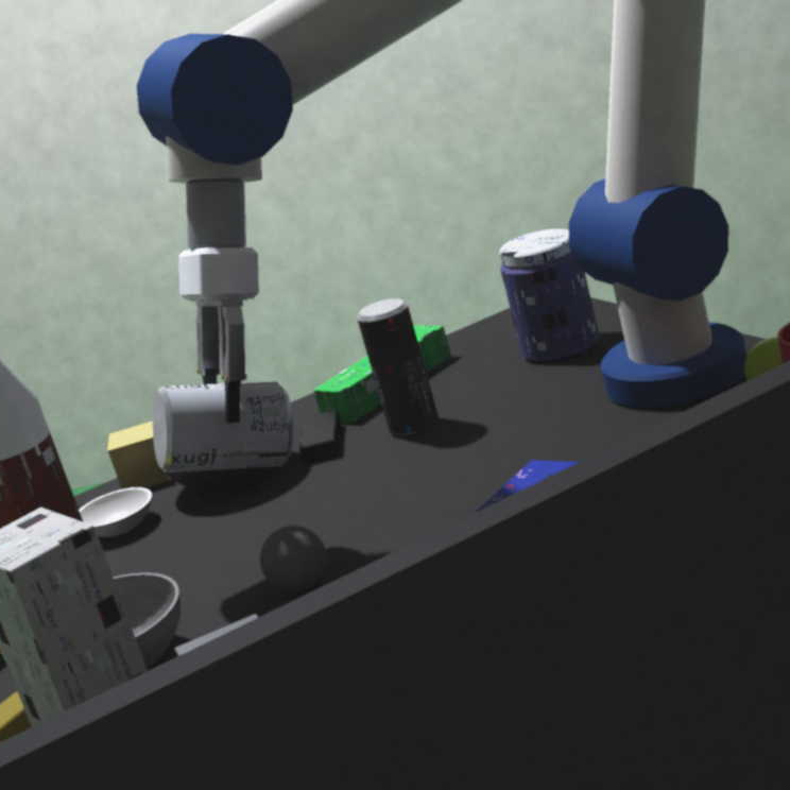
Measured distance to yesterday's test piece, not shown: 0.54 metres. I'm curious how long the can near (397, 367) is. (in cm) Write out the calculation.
Distance ≈ 151.1 cm
Edge pixels: (379, 302), (417, 435)
Apparent size = sqrt((417 - 379)^2 + (435 - 302)^2) = 138 px
Focal length ≈ 1500 px
Actual size = distance * apparent size / focal length = 151.1 * 138 / 1500 = 13.9 cm
